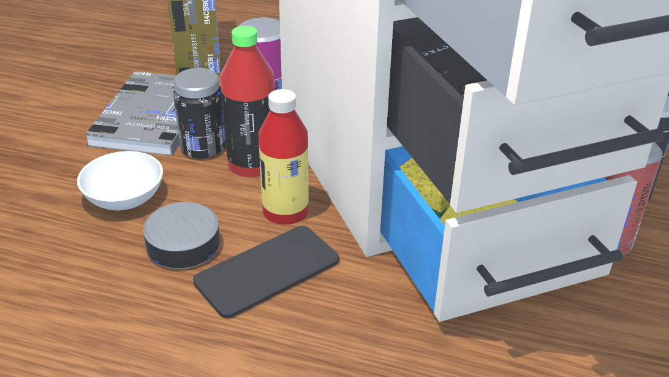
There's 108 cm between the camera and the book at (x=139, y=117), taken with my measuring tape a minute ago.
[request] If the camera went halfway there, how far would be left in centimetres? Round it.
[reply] 54 cm
